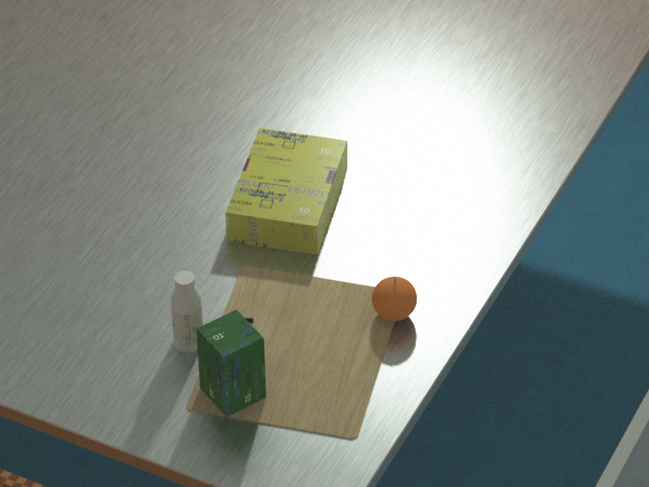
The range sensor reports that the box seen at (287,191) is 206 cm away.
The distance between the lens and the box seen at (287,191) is 206 cm.
